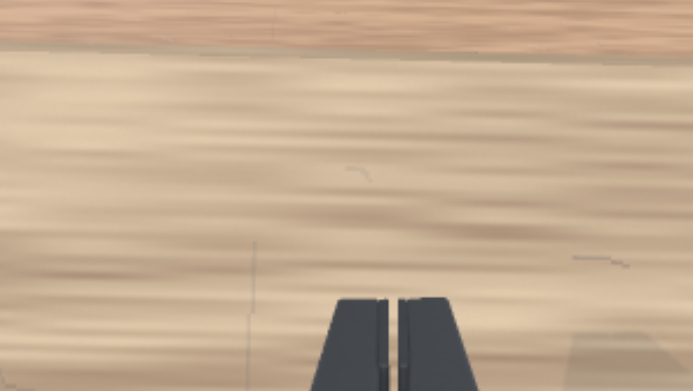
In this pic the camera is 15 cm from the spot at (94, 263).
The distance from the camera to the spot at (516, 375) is 15 cm.
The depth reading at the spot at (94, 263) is 15 cm.
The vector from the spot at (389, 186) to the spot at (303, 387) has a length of 3 cm.
